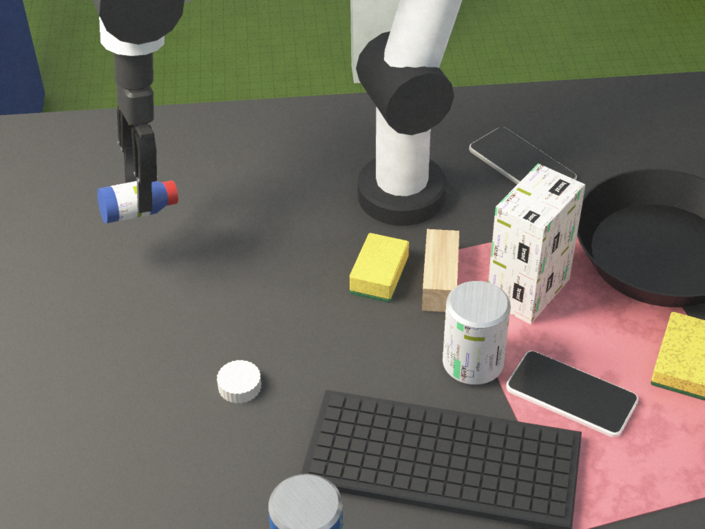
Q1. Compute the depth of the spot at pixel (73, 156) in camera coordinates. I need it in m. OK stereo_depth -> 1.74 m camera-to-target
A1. 1.74 m

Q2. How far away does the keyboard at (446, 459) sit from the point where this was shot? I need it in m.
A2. About 1.33 m

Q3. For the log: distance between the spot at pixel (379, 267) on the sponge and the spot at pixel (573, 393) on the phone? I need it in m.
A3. About 0.29 m

